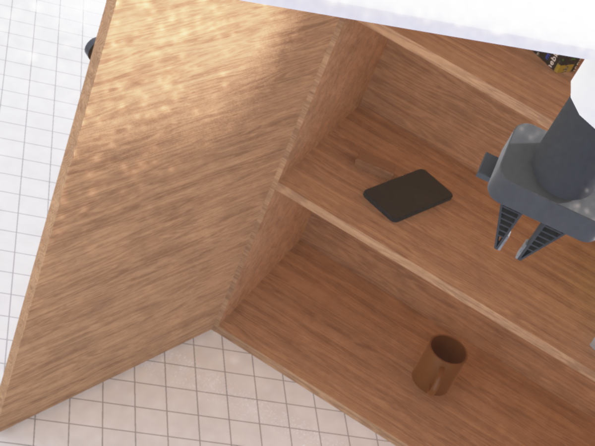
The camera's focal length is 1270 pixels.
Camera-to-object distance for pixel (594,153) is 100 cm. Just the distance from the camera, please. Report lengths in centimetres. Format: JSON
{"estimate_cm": 100}
